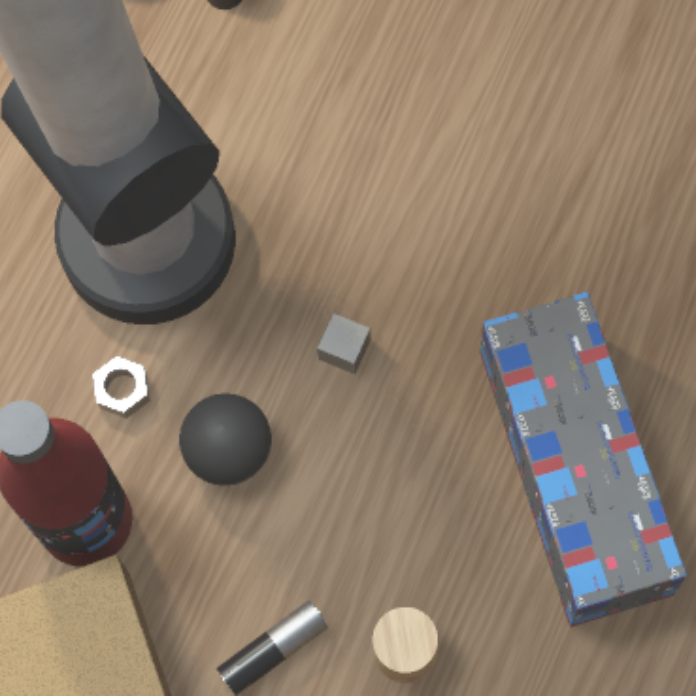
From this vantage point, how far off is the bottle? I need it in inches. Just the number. 46.2
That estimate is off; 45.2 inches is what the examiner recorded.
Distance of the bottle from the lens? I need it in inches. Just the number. 45.2
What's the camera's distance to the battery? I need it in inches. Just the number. 49.6
